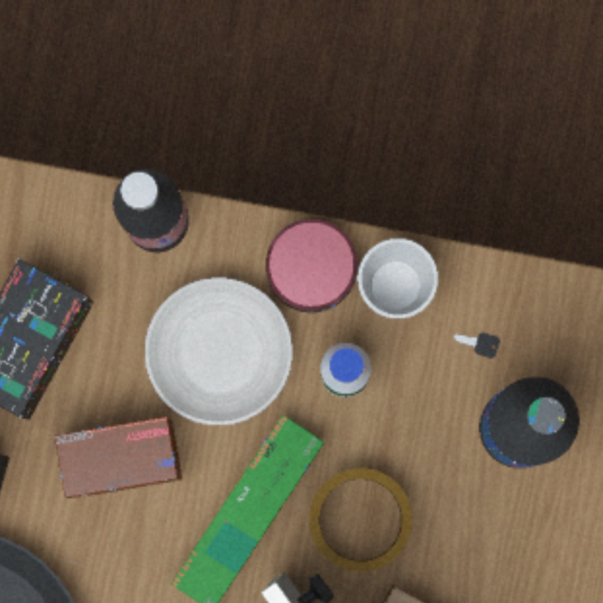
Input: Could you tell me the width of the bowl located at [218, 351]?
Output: The width of the bowl located at [218, 351] is 0.13 m.
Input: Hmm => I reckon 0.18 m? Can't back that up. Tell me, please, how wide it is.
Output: The true width of the bowl located at [218, 351] is 0.13 m.
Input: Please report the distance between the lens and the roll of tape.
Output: The roll of tape has a depth from the camera of 2.39 m.
